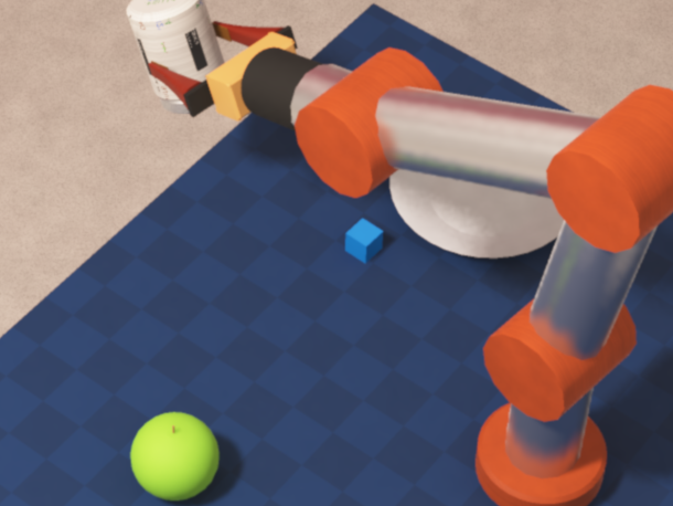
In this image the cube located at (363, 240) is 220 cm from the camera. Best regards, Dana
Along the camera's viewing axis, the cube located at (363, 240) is 220 cm out.
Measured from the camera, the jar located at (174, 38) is 205 cm away.
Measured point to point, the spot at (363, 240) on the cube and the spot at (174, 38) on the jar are 30 cm apart.
